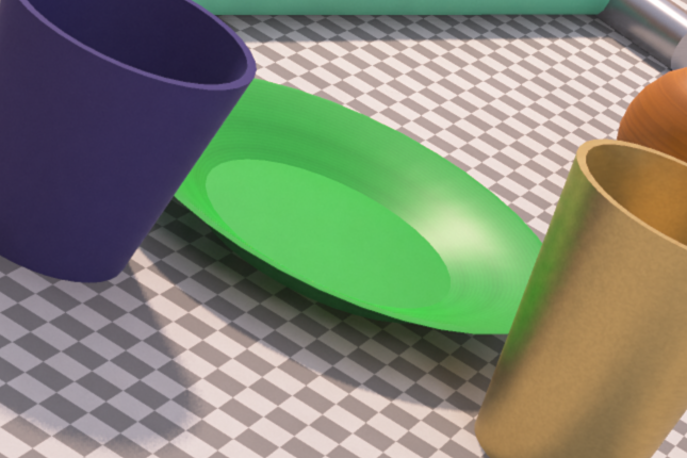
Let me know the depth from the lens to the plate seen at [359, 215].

~945 mm

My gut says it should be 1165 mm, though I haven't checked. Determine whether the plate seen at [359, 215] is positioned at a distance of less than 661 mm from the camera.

no

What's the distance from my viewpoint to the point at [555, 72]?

~1192 mm

